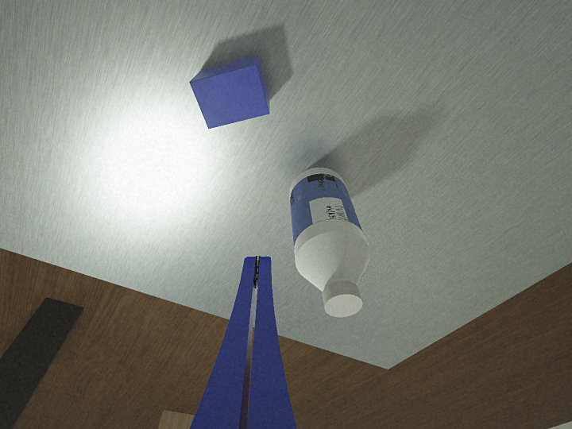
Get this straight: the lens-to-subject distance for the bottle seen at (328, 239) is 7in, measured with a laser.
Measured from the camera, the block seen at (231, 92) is 7in away.
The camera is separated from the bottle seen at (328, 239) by 7in.
